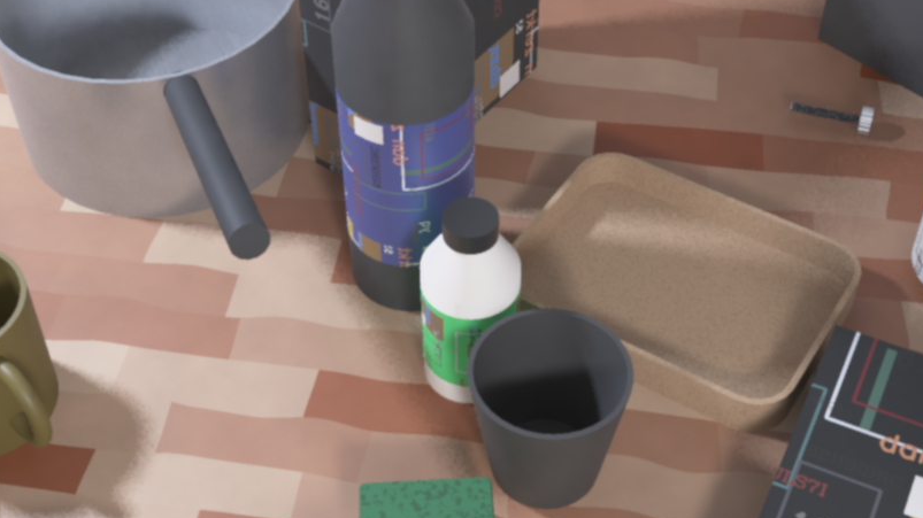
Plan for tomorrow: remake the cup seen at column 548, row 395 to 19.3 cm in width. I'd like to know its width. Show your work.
Depth ~ 73.4 cm
Endpoints: (466, 375), (613, 433)
Size in pixels = sqrt((613 - 466)**2 + (433 - 375)**2) = 158 px
Focal length ~ 1460 px
Physical size = depth * size in pixels / focal length = 73.4 * 158 / 1460 = 7.9 cm
